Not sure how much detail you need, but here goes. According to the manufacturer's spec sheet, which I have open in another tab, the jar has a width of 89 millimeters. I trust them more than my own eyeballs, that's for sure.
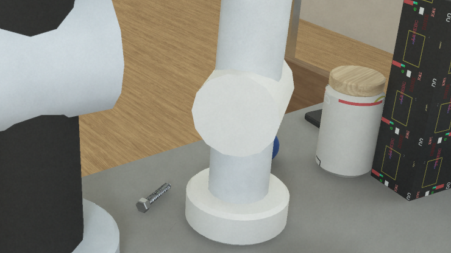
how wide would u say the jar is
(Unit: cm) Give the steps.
True size = 8.9 cm (as stated)
No estimate is needed, so the answer is 8.9 cm.
